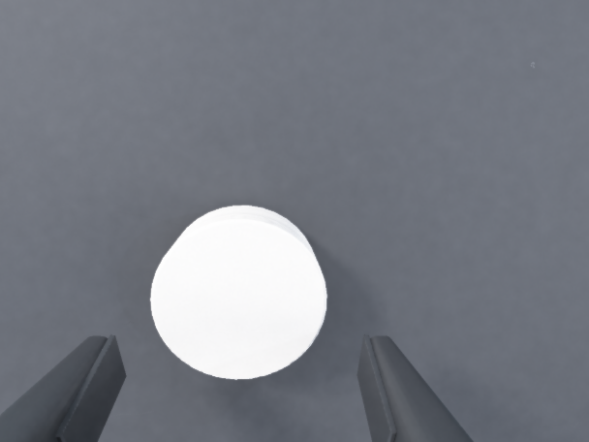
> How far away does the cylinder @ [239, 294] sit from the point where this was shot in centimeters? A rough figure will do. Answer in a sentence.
The range from the camera to the cylinder @ [239, 294] is 11 cm.
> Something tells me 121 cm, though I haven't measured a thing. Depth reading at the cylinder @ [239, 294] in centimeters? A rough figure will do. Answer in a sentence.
Measured from the camera, the cylinder @ [239, 294] is 11 cm away.
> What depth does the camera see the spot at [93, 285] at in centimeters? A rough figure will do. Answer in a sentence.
Relative to the camera, the spot at [93, 285] sits at a depth of 13 cm.
